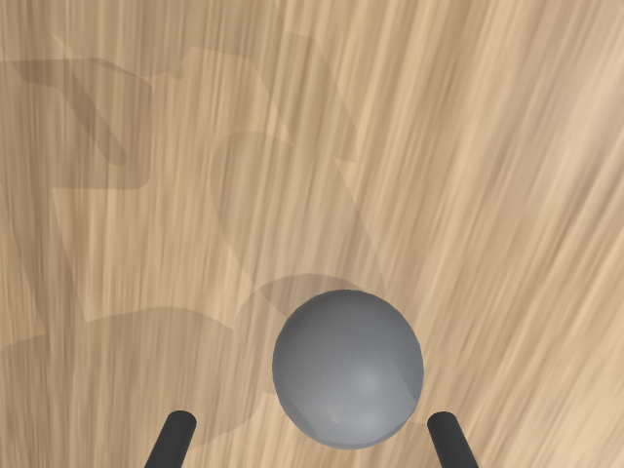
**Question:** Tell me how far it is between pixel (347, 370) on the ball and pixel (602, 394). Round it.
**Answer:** 0.12 metres

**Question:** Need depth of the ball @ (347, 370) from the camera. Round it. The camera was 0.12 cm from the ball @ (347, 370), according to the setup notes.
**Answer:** About 0.12 metres, going by the photo. Is 0.12 cm a typo?

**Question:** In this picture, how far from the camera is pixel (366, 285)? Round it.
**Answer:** 0.17 metres

